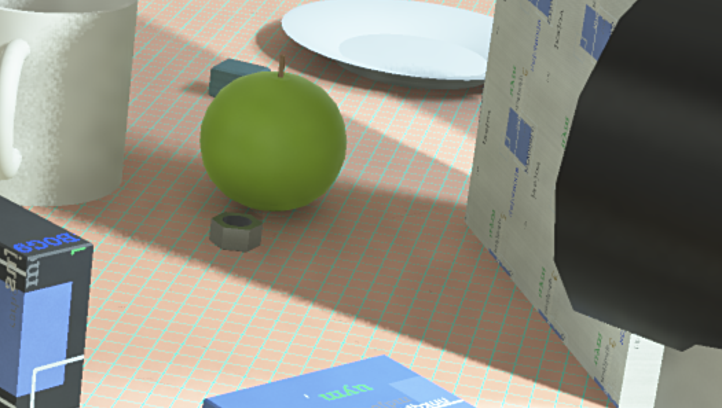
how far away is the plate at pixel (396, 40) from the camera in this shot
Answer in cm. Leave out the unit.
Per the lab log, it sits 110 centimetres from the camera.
110
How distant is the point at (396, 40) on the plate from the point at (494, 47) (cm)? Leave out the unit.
23.9
